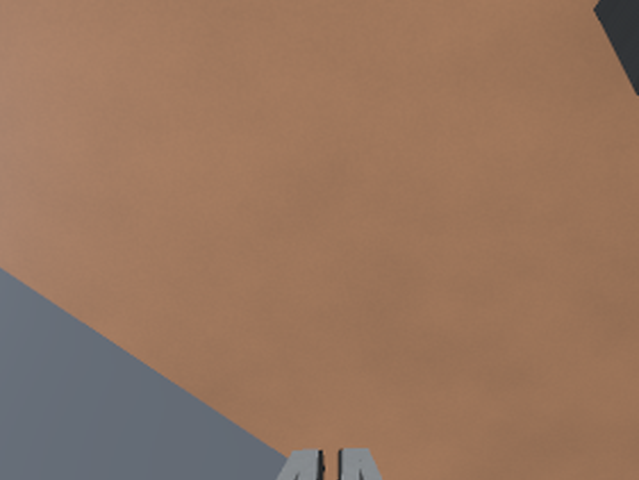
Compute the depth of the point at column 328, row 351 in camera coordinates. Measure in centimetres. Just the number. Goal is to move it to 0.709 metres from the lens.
22
